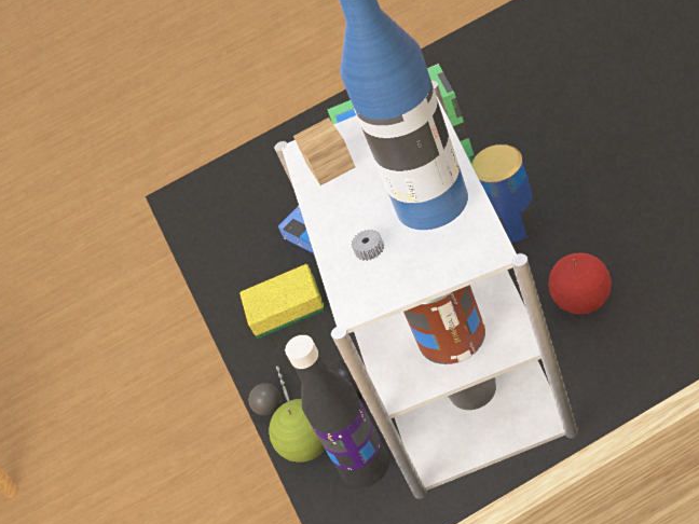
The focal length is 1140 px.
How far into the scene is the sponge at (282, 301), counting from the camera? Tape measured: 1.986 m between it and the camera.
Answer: The sponge at (282, 301) has a depth from the camera of 1.986 m.
